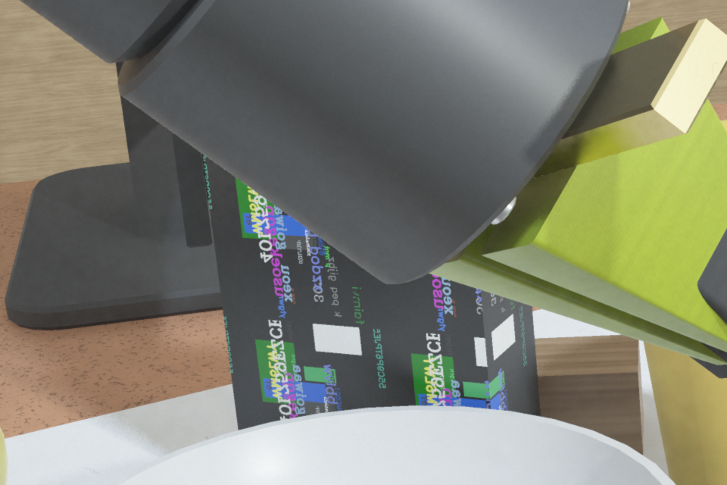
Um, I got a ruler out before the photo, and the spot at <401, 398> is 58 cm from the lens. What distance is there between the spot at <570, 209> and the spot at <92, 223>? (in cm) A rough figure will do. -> 66
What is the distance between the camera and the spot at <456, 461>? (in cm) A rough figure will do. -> 56
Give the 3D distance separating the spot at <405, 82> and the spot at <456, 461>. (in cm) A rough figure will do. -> 31
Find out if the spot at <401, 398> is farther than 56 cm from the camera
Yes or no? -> Yes
